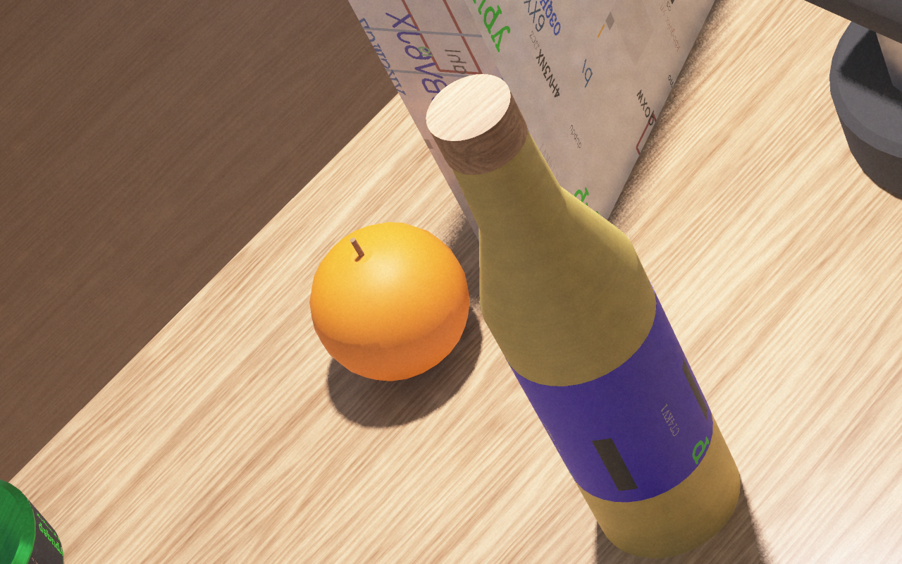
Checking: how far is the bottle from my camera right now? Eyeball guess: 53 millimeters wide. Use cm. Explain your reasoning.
Actual size ≈ 5.9 cm
Opposite edges: (501, 350), (648, 279)
Size in the image = √((648 - 501)² + (350 - 279)²) = 163 px
Focal length ≈ 2310 px
Distance = focal length · actual size / size in the image = 2310 · 5.9 / 163 = 83.6 cm
